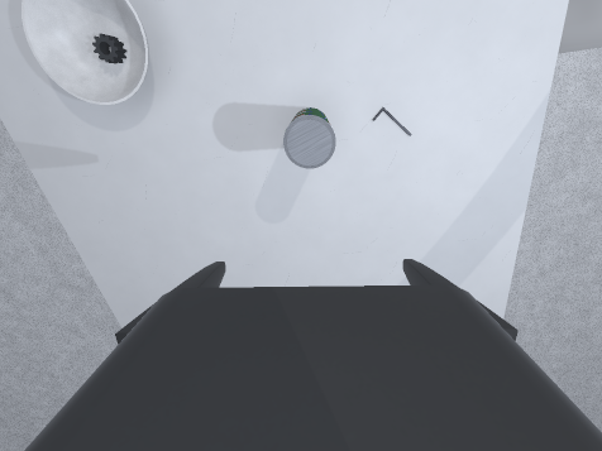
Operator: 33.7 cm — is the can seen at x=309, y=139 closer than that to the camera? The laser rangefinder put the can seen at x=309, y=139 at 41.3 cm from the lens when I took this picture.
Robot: no
